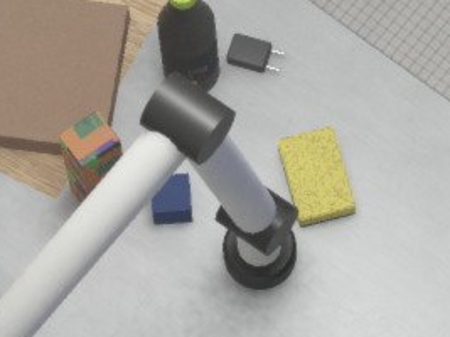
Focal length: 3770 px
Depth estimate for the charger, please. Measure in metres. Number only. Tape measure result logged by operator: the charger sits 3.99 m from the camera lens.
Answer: 3.99
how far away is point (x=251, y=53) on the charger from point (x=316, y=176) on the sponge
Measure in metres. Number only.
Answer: 0.16
